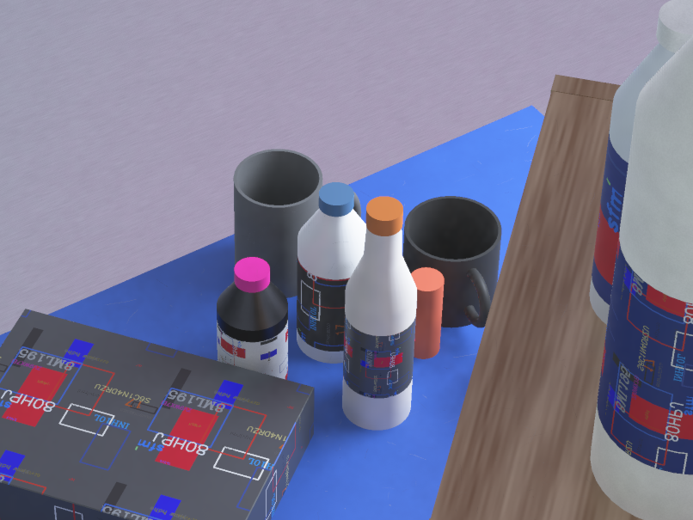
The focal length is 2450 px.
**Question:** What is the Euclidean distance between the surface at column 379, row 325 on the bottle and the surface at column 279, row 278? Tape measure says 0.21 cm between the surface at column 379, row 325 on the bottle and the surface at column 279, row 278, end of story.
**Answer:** It looks closer to 0.209 m, so I'd double-check that 0.21 cm.

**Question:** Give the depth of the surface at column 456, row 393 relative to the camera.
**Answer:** approximately 2.149 m

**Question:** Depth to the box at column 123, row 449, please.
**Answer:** approximately 2.012 m

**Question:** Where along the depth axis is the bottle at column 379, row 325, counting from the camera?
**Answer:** approximately 2.028 m

